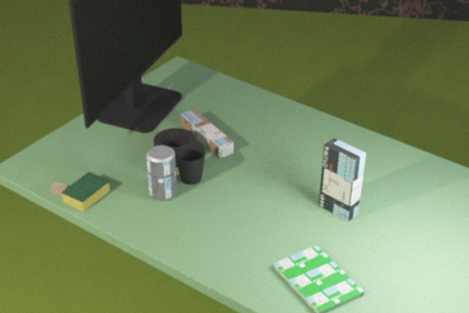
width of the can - 0.07 metres
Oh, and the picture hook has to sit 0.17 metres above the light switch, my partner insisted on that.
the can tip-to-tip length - 0.13 metres
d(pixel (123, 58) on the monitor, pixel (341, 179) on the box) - 0.67 metres
